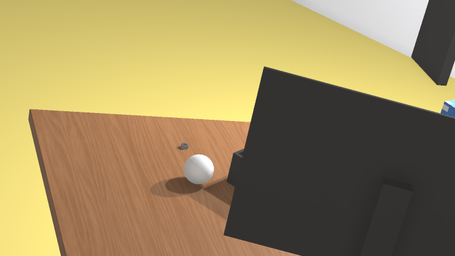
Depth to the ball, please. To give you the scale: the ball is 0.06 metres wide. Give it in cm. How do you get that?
True size = 6.0 cm, as given
Edges: (184, 169), (213, 169)
Size in the image = 213 - 184 = 29 px
Focal length ≈ 1040 px
Depth = focal length * true size / size in the image = 1040 * 6.0 / 29 = 215.2 cm
